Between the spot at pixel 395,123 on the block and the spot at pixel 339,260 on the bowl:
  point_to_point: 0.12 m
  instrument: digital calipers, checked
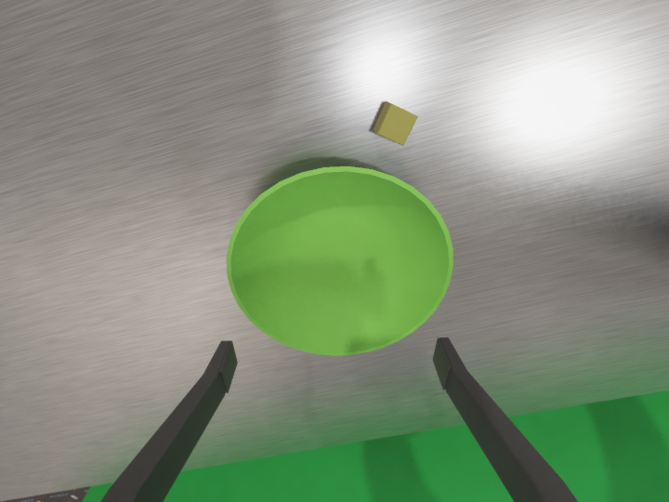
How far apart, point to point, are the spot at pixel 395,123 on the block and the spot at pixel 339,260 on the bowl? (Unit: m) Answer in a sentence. Going straight from the spot at pixel 395,123 on the block to the spot at pixel 339,260 on the bowl covers 0.12 m.
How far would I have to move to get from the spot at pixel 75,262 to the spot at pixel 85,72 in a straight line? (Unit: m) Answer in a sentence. From the spot at pixel 75,262 to the spot at pixel 85,72 it is 0.158 m.
